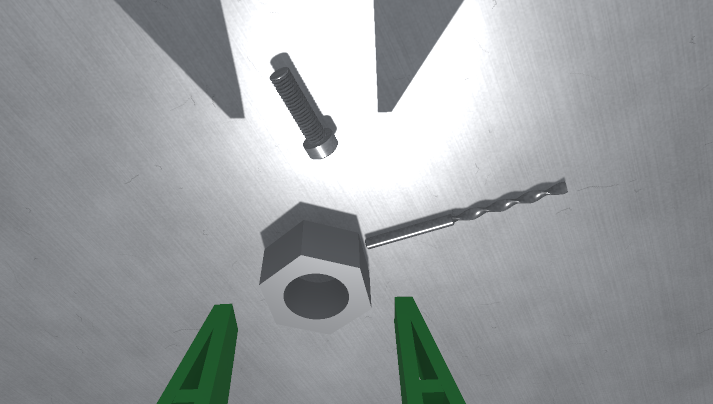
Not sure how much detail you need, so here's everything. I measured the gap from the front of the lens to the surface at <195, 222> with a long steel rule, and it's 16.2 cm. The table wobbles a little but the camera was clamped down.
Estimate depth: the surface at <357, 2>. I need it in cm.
It's 12.7 cm away.
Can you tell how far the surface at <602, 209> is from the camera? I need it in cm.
The depth is 16.3 cm.
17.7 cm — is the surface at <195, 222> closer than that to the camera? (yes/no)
yes
